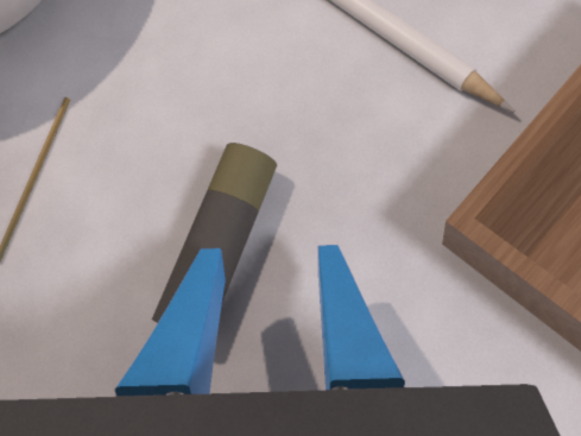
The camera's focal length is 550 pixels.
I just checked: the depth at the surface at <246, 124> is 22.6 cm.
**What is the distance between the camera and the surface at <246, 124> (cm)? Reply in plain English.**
You said it's 22.6 cm.

